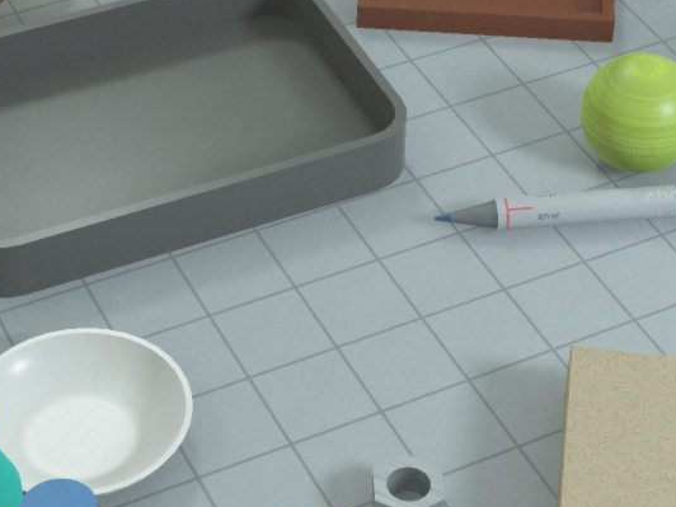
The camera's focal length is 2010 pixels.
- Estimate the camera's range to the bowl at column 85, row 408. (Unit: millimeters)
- Roughly 982 millimeters
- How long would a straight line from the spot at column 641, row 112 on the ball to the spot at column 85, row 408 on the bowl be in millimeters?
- Roughly 337 millimeters
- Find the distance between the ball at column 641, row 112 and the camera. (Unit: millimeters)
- Roughly 1078 millimeters
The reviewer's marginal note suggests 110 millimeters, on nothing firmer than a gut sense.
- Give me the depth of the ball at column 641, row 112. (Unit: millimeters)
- Roughly 1078 millimeters
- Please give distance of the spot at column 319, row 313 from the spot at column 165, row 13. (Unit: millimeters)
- Roughly 250 millimeters
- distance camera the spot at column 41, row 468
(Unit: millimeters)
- Roughly 953 millimeters
